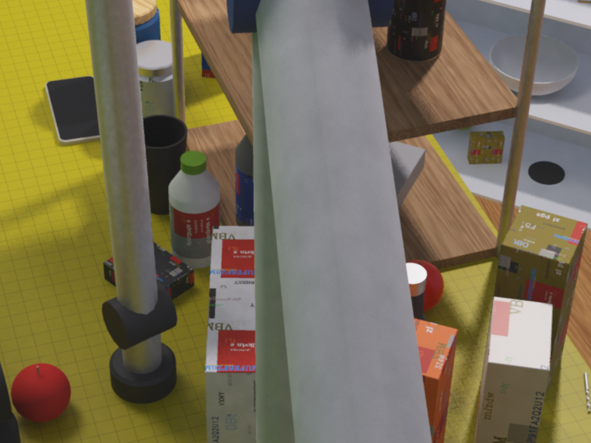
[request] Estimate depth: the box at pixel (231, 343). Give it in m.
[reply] about 1.442 metres
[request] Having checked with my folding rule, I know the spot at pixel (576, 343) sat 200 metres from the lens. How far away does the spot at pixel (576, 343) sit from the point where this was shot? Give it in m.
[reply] Roughly 2.99 metres. The 200 metres figure must have the wrong number or unit.
